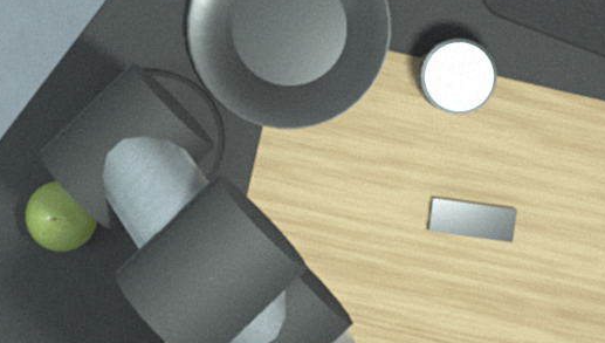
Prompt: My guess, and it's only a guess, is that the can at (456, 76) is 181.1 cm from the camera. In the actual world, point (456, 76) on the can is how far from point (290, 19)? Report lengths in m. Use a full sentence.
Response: A straight line from point (456, 76) on the can to point (290, 19) would be 0.198 m long.

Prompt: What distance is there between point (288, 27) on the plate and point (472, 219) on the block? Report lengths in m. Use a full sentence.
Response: From point (288, 27) on the plate to point (472, 219) on the block it is 0.251 m.

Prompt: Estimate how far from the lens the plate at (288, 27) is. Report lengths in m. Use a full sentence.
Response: The camera sees the plate at (288, 27) at a depth of 1.42 m.

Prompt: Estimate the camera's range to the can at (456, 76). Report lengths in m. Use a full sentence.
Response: The camera is separated from the can at (456, 76) by 1.3 m.

